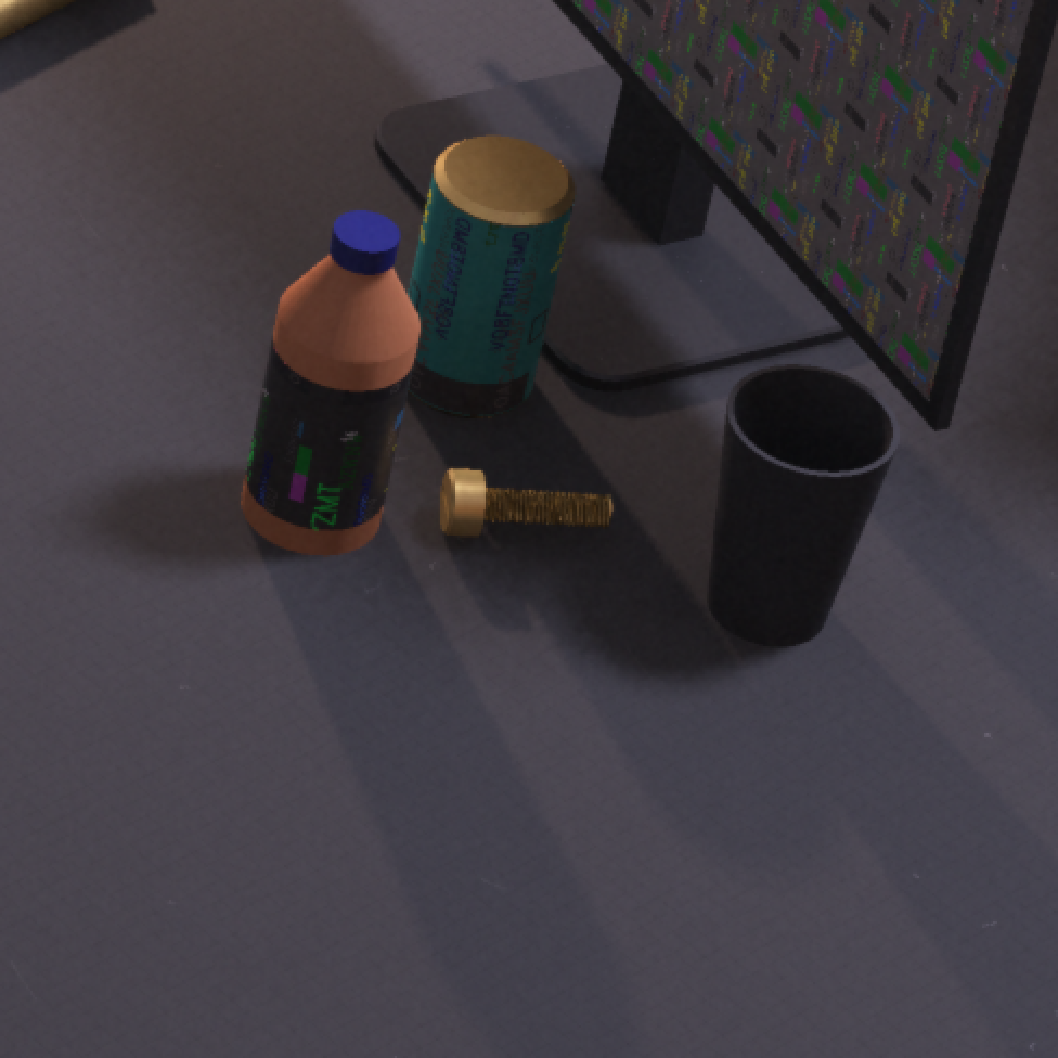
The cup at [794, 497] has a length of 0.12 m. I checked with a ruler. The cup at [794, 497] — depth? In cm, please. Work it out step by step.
True size = 12.0 cm (from the question)
Edge pixels: (788, 645), (819, 367)
Size in pixels = sqrt((819 - 788)**2 + (645 - 367)**2) = 280 px
Focal length ~ 7740 px
Depth = focal length * true size / size in pixels = 7740 * 12.0 / 280 = 331.7 cm
